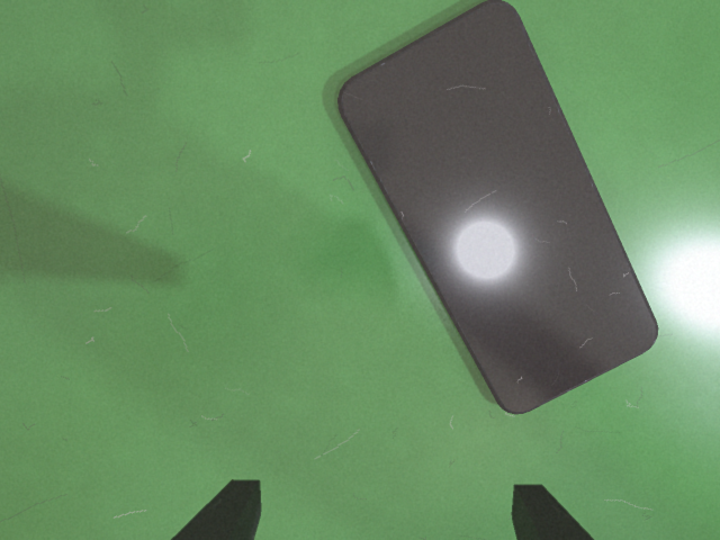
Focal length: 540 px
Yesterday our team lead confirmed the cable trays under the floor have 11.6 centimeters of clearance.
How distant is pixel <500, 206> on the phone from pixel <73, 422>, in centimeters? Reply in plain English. Around 19.9 centimeters.
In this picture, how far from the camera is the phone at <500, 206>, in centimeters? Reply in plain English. Maybe 20.4 centimeters.
